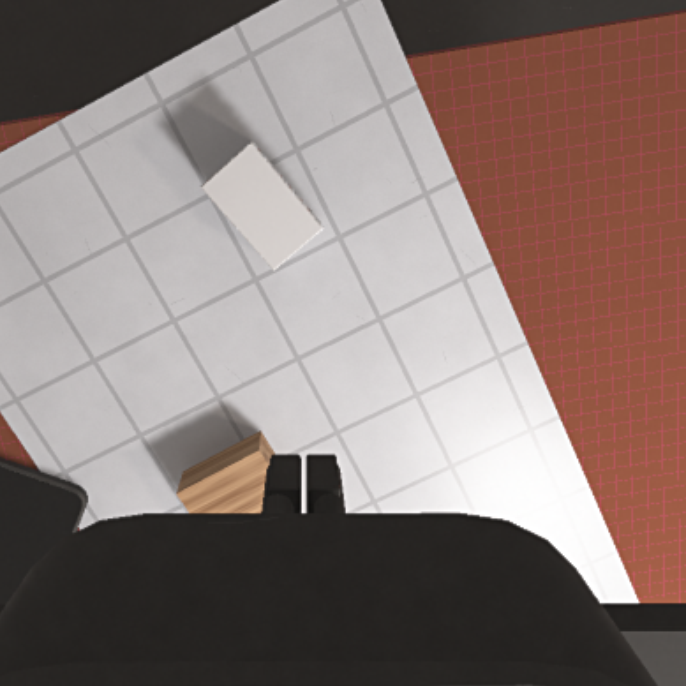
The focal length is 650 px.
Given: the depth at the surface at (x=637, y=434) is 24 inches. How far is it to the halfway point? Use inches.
12 inches.
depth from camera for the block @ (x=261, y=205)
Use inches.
18.6 inches.
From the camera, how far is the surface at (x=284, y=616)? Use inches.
3.7 inches.
